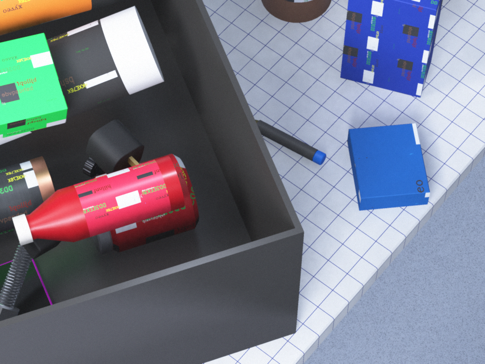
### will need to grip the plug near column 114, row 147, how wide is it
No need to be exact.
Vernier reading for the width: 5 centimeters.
5 centimeters

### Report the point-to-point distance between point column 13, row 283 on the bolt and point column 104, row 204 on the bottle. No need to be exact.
About 13 centimeters

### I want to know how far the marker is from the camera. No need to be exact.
About 166 centimeters

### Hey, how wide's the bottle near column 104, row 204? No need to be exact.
About 5 centimeters

